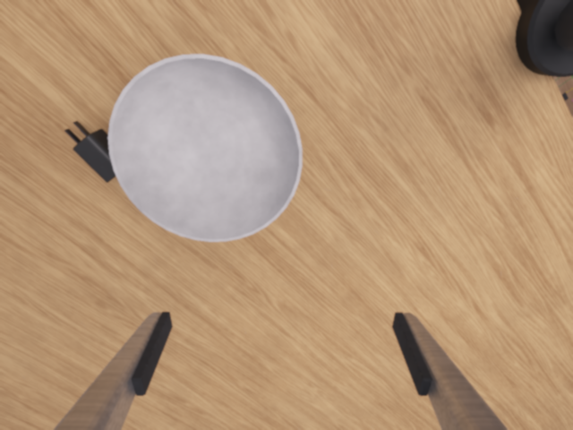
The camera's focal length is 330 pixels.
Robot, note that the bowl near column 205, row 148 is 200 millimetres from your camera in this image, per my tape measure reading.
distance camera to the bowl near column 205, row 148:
200 millimetres
